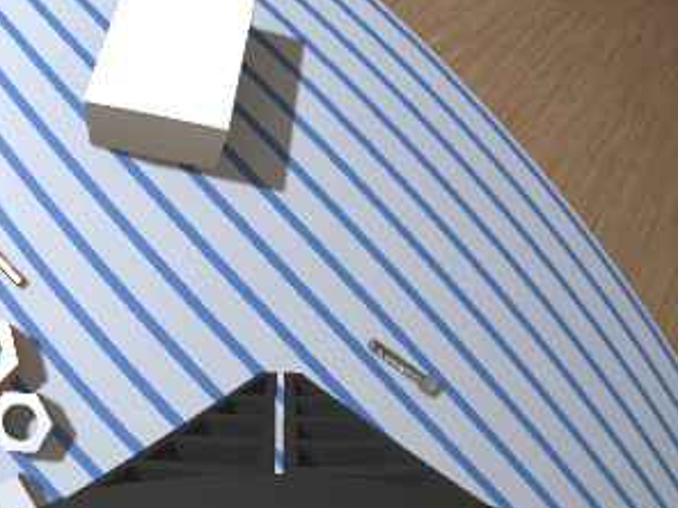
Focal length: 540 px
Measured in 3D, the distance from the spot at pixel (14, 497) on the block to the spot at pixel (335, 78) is 35cm.
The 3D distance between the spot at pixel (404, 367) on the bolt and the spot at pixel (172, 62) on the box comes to 23cm.
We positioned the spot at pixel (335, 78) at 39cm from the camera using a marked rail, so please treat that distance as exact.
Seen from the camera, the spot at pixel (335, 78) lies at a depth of 39cm.
